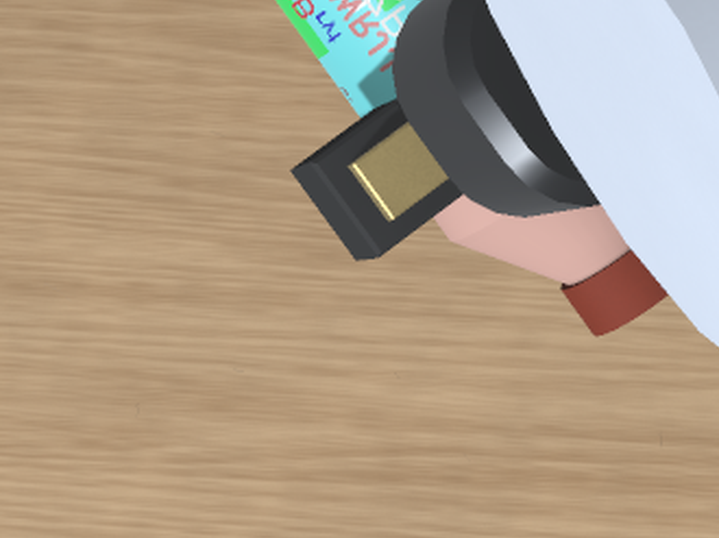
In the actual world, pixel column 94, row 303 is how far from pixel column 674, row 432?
0.378 meters
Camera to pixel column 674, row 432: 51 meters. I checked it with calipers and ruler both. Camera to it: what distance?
I think there's been a mix-up: it looks like 1.501 meters, not 51 meters.
